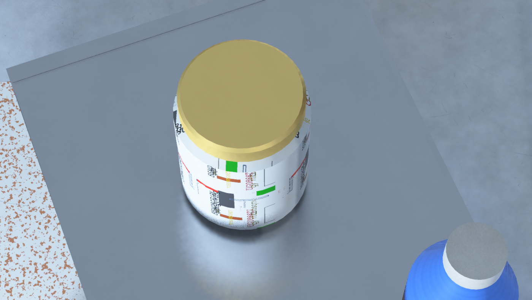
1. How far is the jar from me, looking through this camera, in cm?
Close to 74.9 centimeters.
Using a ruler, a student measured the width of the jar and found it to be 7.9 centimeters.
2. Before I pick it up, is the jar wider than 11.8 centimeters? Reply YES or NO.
NO
